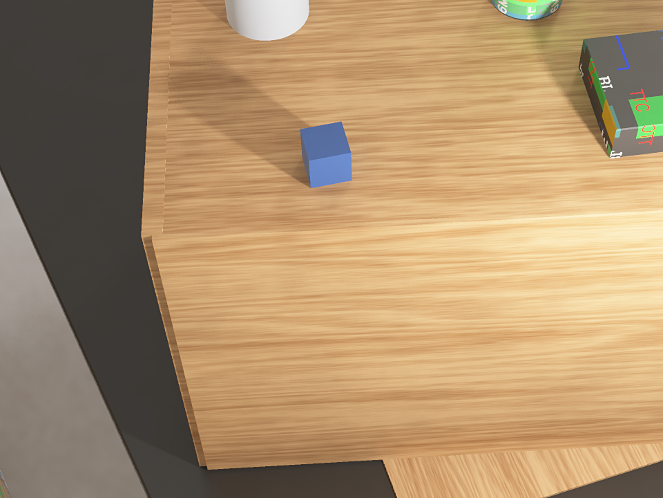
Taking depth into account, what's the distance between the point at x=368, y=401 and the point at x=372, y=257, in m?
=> Somewhere around 0.188 m.
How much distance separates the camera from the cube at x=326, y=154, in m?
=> Looks like 0.8 m.
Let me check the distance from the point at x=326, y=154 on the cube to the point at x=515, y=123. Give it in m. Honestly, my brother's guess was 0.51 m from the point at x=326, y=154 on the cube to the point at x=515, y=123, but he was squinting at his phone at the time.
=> It comes to 0.137 m.
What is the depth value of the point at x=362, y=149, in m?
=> Maybe 0.838 m.
